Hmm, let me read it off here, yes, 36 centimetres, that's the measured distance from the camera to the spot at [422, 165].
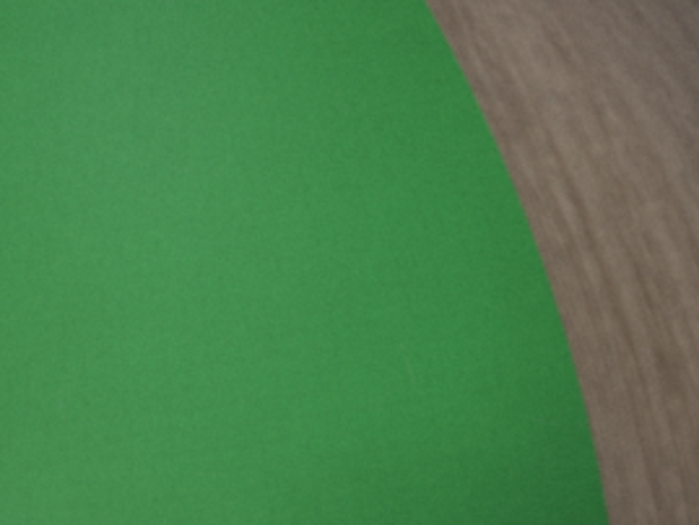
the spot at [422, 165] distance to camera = 36 centimetres
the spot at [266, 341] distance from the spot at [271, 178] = 10.6 centimetres
